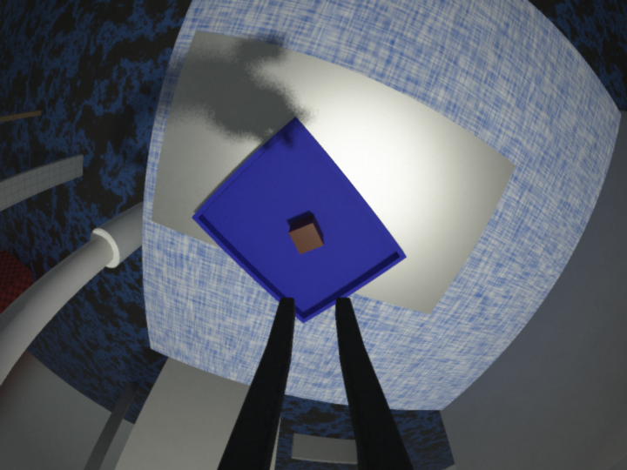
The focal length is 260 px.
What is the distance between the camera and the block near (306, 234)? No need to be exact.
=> ~0.35 m
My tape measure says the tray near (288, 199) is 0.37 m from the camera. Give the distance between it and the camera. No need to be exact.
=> 0.37 m
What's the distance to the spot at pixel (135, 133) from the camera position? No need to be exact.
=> ~1 m
